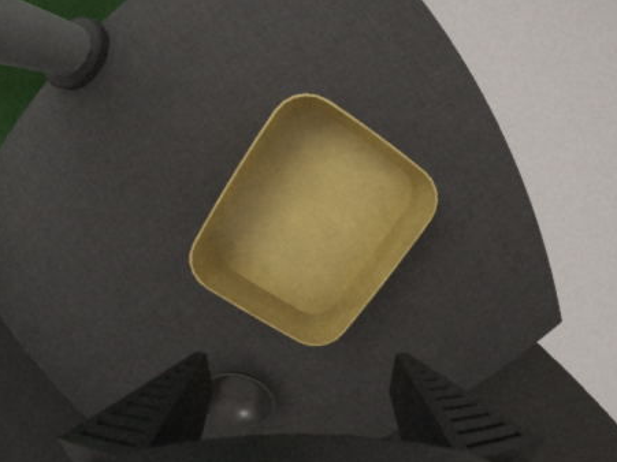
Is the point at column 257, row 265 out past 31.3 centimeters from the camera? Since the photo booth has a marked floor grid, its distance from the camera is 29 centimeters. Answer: no
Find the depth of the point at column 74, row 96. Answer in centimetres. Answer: 24.7 centimeters
